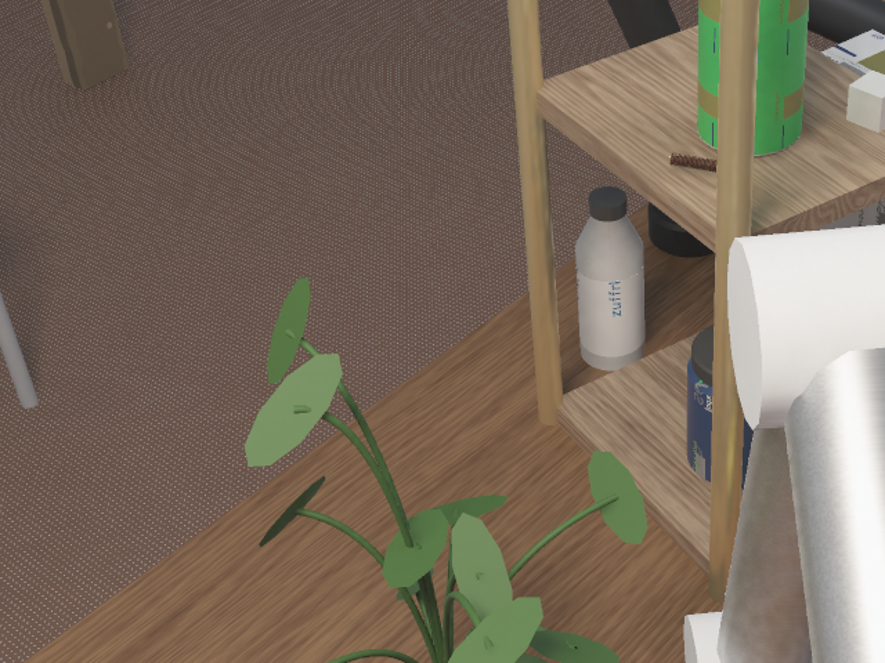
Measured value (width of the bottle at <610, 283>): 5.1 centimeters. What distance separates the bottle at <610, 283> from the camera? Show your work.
Physical size = 5.1 cm (as stated)
Edges: (576, 279), (643, 276)
Apparent size = sqrt((643 - 576)^2 + (279 - 276)^2) = 67 px
Focal length: about 1530 px
Distance = focal length * physical size / apparent size = 1530 * 5.1 / 67 = 116.5 cm
